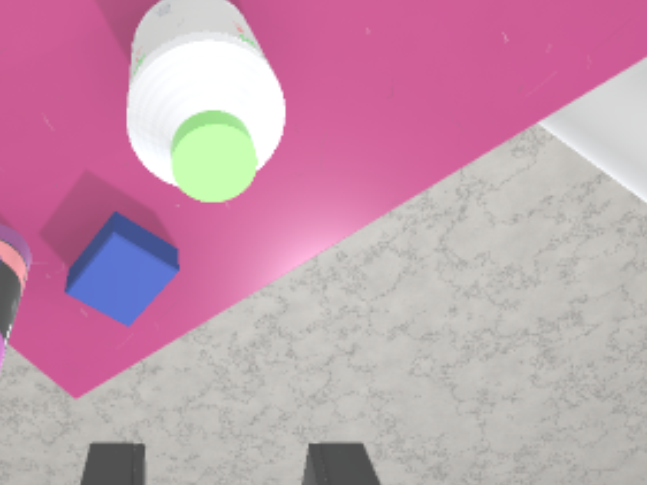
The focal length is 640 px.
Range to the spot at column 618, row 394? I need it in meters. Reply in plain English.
About 1.891 m from the camera.
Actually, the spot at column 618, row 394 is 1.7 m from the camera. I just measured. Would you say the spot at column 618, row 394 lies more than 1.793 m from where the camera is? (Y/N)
N
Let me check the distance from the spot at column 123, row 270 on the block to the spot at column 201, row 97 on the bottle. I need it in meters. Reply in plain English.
It comes to 0.15 m.
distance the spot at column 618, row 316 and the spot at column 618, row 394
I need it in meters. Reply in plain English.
Straight line: 0.25 m.
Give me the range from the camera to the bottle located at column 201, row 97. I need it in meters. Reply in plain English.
The camera is 0.203 m from the bottle located at column 201, row 97.
